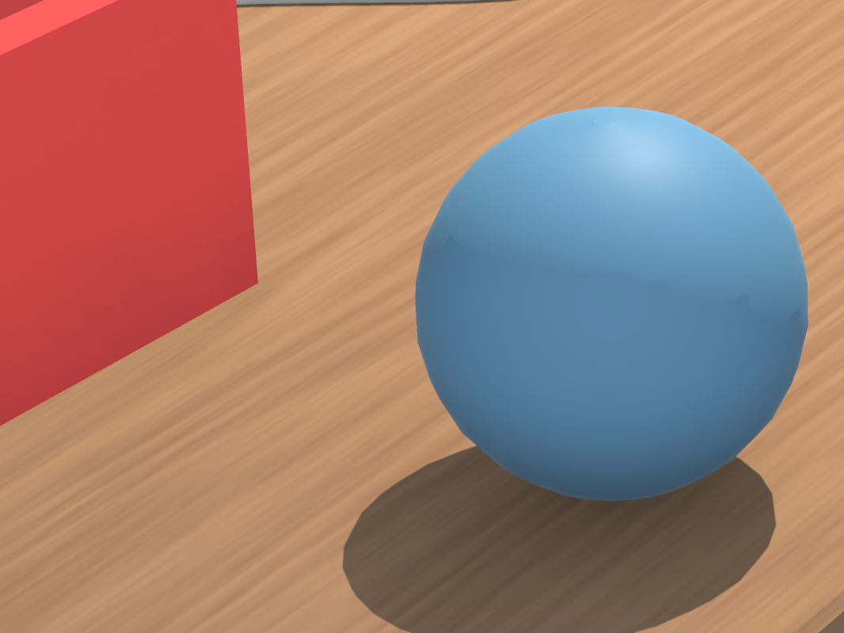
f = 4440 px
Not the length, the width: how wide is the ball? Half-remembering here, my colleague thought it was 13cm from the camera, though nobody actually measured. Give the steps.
Distance ~ 81.7 cm
Edges: (472, 164), (749, 441)
Size in pixels = sqrt((749 - 472)**2 + (441 - 164)**2) = 392 px
Physical size = distance * size in pixels / focal length = 81.7 * 392 / 4440 = 7.2 cm
